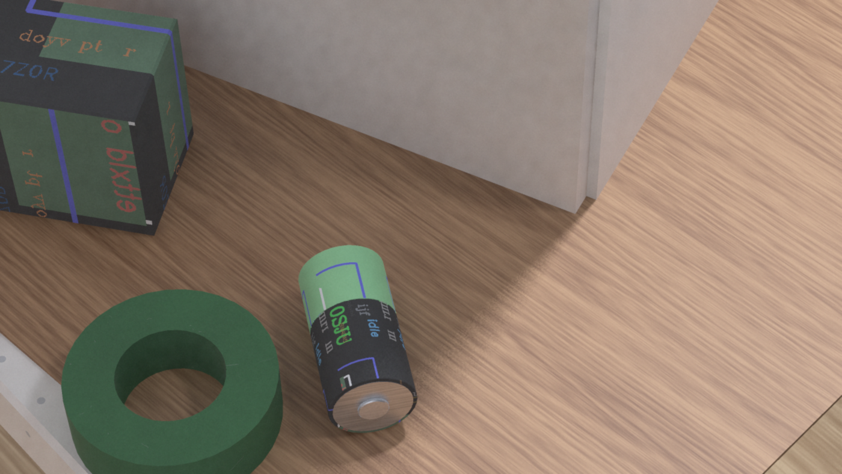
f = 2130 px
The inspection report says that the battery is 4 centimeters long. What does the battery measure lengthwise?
4 centimeters.
